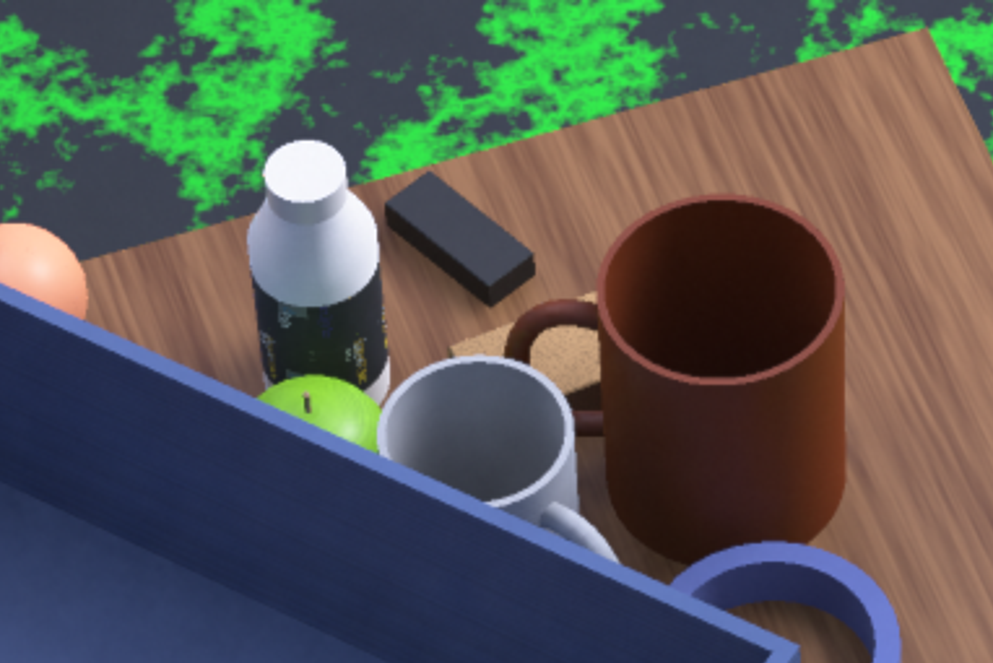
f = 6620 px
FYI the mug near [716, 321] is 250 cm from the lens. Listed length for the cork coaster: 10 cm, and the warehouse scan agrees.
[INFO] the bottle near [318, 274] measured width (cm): 5
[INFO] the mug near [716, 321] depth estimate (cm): 250
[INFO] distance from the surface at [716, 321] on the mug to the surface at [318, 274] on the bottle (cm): 16
